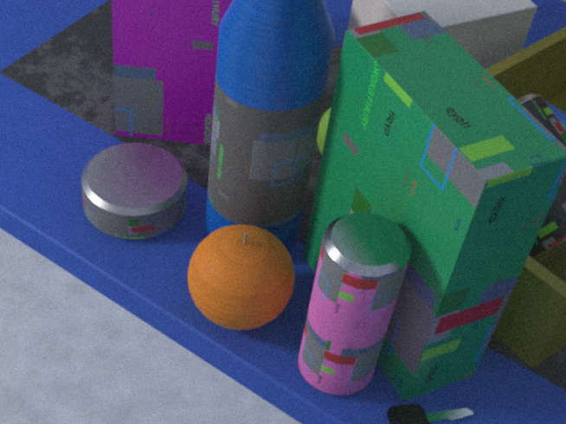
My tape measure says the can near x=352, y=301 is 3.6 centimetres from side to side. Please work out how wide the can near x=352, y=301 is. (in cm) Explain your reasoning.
Physical size ~ 3.6 cm (given)
There's nothing to calculate: the width is 3.6 cm.
